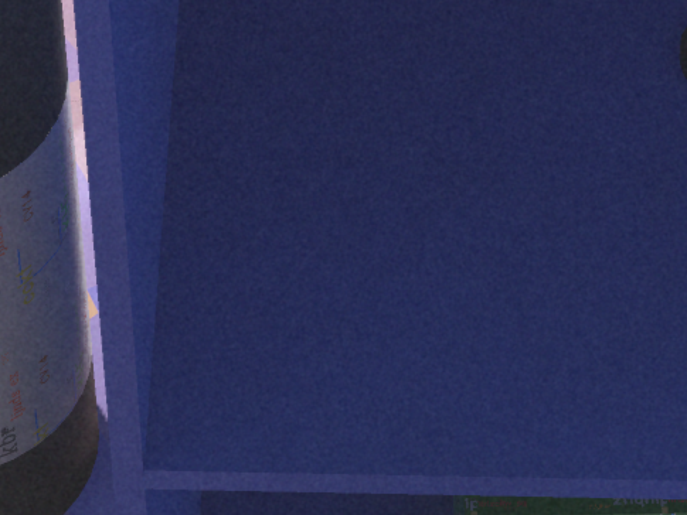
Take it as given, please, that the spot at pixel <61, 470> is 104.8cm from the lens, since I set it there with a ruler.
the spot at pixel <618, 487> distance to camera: 83.8cm
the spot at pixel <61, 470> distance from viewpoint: 104.8cm
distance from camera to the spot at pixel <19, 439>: 102.2cm
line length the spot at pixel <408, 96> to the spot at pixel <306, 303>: 6.6cm
